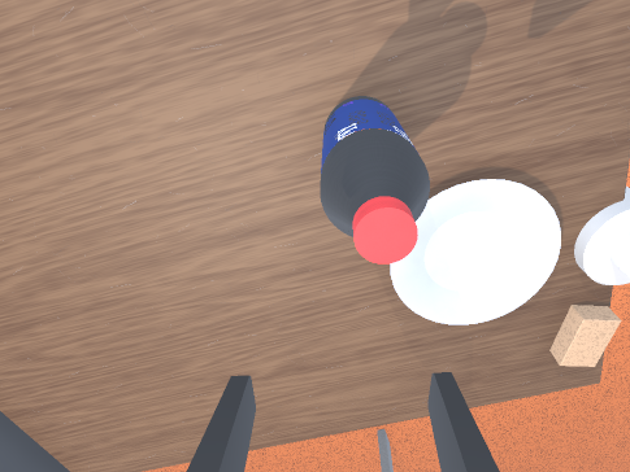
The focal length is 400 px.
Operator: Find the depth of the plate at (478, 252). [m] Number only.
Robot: 0.385
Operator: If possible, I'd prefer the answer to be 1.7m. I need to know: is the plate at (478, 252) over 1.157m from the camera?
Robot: No
